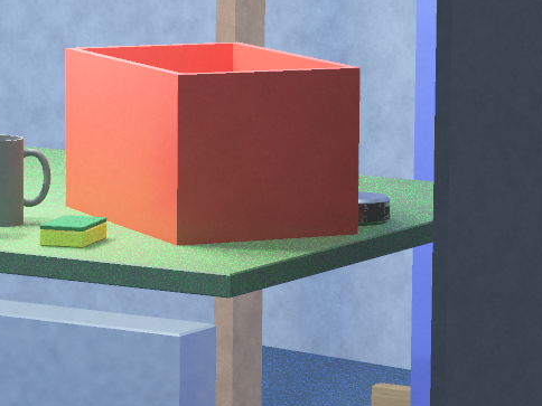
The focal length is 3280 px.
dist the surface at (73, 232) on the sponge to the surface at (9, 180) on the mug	0.7 ft.
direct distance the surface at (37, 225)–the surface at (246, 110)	1.1 ft.
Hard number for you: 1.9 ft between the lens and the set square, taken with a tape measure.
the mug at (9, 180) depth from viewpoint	14.2 ft.
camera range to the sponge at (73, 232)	13.7 ft.
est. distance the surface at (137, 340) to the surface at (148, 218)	4.6 ft.
